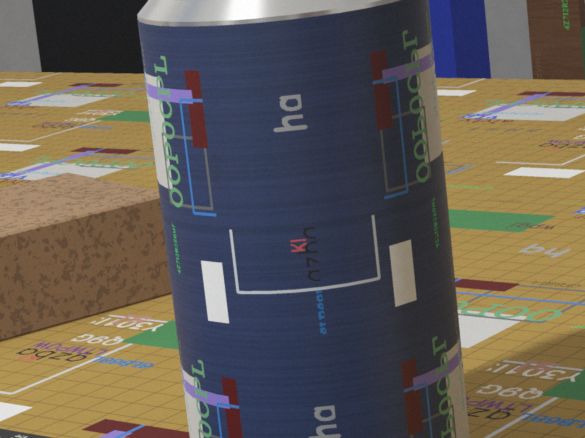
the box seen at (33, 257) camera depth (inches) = 26
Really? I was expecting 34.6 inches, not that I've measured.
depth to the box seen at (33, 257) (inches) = 26
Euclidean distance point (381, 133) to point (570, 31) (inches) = 67.5
